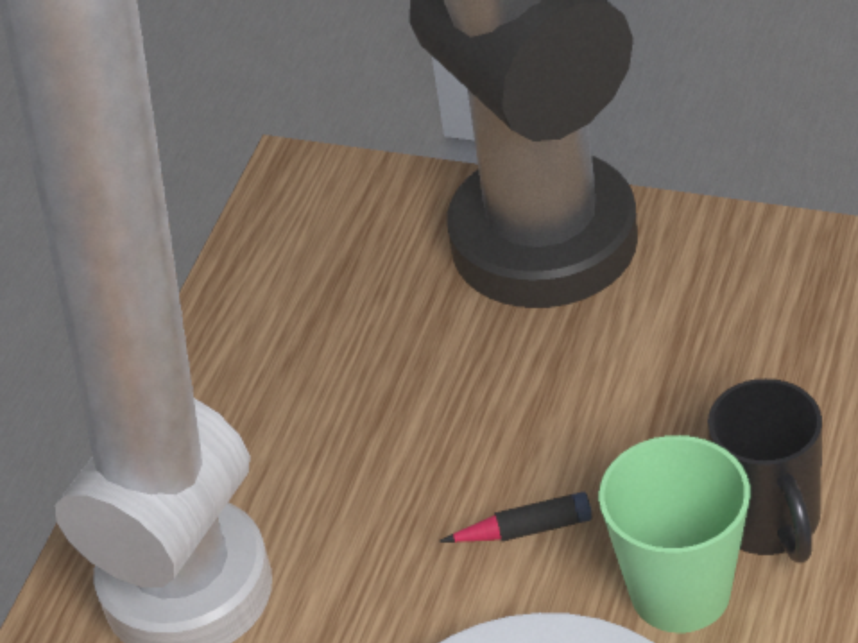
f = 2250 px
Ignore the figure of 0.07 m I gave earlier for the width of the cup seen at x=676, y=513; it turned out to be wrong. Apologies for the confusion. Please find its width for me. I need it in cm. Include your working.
Distance ≈ 128.7 cm
Endpoints: (617, 553), (745, 511)
Span in the image = √((745 - 617)² + (553 - 511)²) = 135 px
Real span = distance × span in the image / focal length = 128.7 × 135 / 2250 = 7.7 cm
